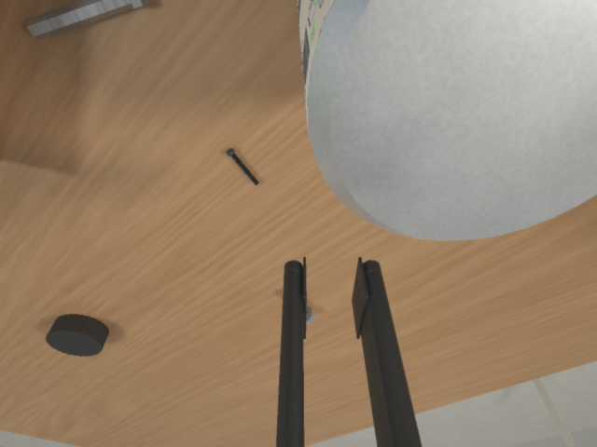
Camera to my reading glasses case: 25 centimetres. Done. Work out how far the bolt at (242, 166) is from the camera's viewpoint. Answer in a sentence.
The bolt at (242, 166) has a depth from the camera of 19.3 centimetres.
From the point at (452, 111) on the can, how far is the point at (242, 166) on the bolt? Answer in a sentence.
Going straight from the point at (452, 111) on the can to the point at (242, 166) on the bolt covers 14.5 centimetres.
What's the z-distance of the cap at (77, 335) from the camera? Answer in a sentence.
The camera sees the cap at (77, 335) at a depth of 28.7 centimetres.
